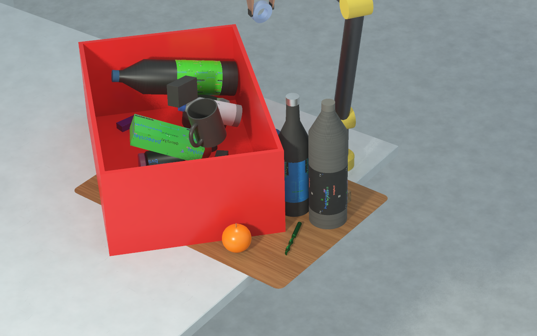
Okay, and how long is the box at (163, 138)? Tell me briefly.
It's about 0.18 metres long.
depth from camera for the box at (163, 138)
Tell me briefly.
Approximately 3.06 metres.
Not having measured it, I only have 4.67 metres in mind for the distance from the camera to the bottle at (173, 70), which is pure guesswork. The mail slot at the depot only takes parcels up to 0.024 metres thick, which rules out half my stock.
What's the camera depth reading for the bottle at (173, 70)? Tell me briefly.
Looks like 3.28 metres.
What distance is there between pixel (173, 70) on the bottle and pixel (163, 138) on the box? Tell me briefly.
My estimate is 0.28 metres.
